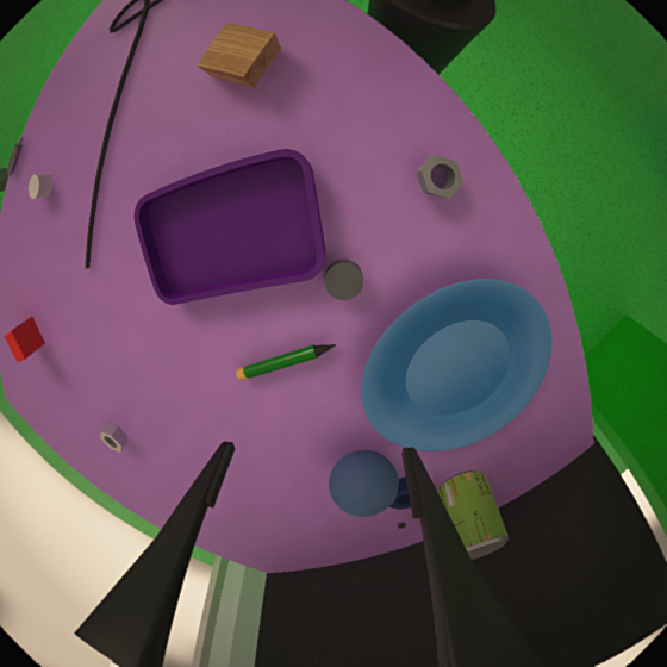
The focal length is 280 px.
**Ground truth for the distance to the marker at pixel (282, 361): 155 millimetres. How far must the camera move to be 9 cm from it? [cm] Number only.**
6.5

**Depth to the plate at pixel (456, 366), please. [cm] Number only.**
16

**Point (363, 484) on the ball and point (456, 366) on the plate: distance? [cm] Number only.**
9.7

